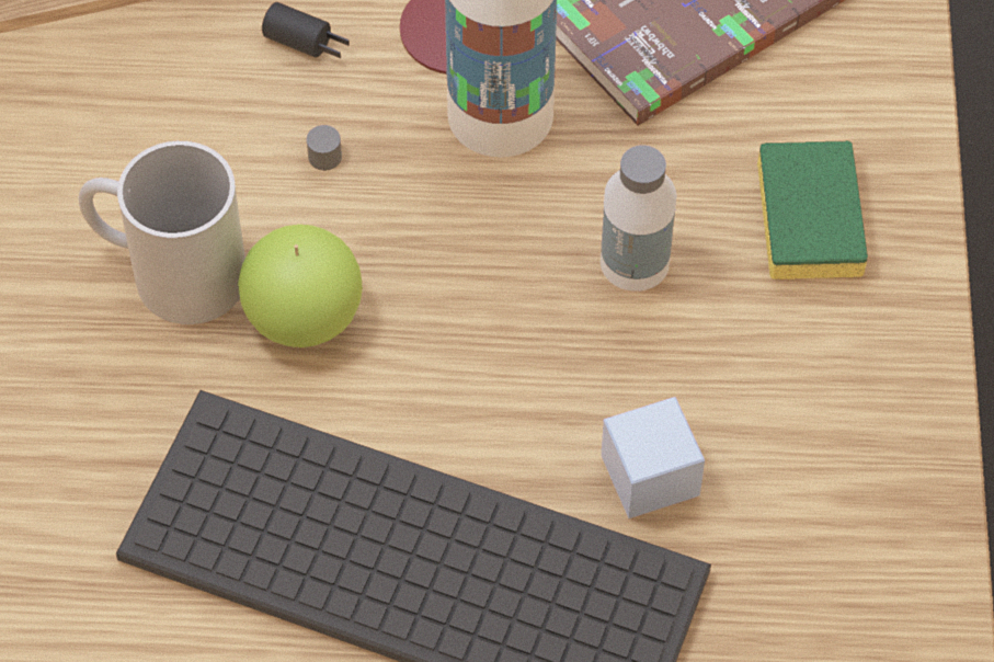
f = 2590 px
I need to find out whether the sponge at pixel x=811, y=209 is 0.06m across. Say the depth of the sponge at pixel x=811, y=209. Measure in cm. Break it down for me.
Real size ≈ 6.9 cm
Endpoints: (763, 215), (861, 204)
Apparent size = √((861 - 763)² + (215 - 204)²) = 99 px
Depth = focal length × real size / apparent size = 2590 × 6.9 / 99 = 180.5 cm
